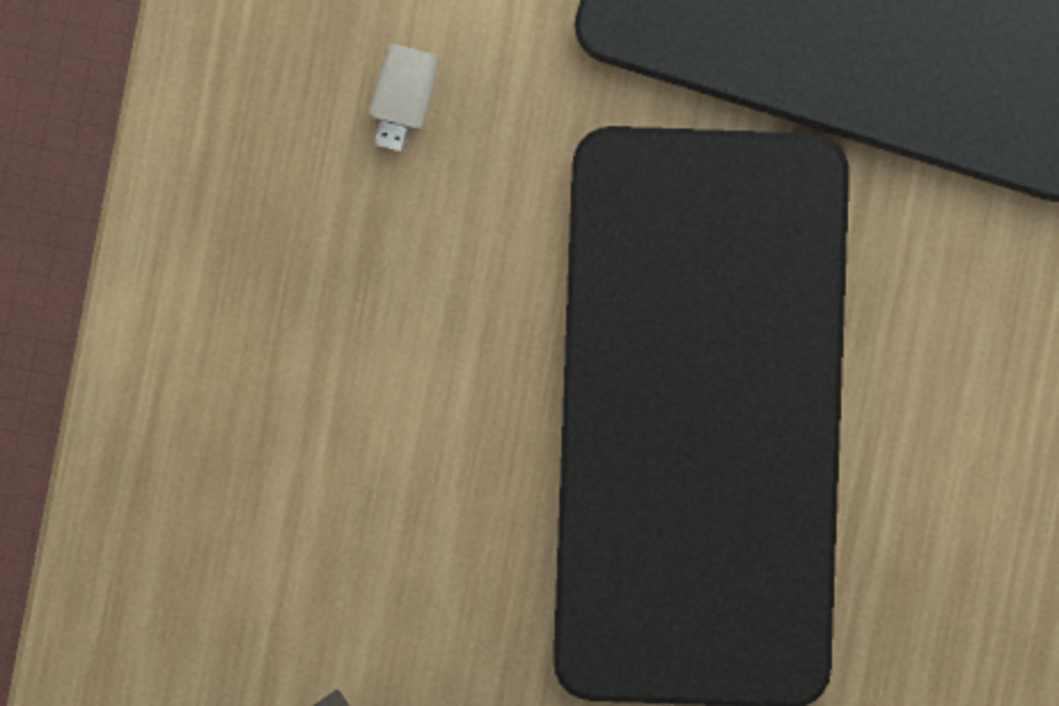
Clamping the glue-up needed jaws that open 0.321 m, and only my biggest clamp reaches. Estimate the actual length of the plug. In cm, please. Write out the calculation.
Distance ≈ 105.9 cm
Edge pixels: (388, 146), (414, 51)
Apparent size = √((414 - 388)² + (146 - 51)²) = 98 px
Focal length ≈ 4020 px
Physical size = distance × apparent size / focal length = 105.9 × 98 / 4020 = 2.6 cm
